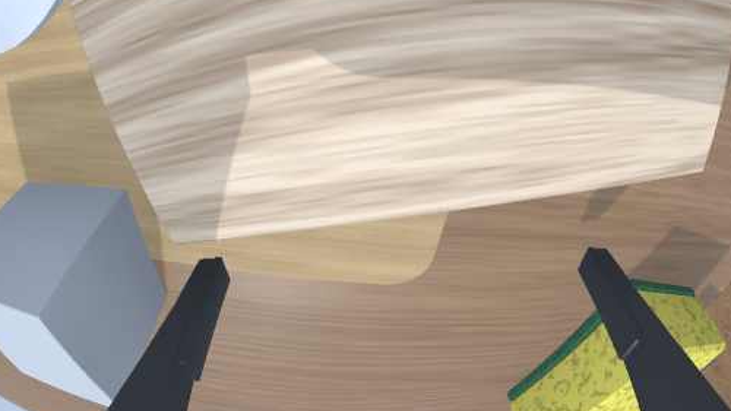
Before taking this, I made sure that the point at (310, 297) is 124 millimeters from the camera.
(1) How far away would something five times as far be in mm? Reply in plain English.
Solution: It works out to 620 millimeters.
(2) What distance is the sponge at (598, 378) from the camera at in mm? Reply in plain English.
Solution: That's 122 millimeters.
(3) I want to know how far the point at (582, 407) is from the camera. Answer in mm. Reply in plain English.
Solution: The camera is 125 millimeters from the point at (582, 407).
